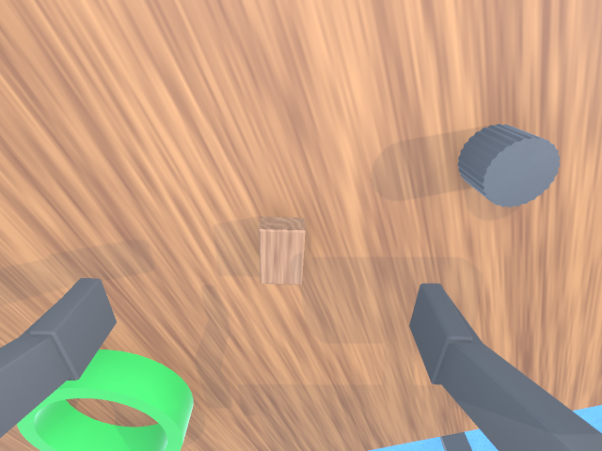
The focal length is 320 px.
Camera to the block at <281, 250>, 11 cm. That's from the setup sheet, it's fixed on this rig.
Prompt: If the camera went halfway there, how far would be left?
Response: 5.5 cm

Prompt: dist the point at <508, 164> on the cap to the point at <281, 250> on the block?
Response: roughly 7.3 cm

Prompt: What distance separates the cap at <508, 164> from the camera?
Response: roughly 8.9 cm

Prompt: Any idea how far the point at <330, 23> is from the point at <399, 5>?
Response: roughly 1.8 cm

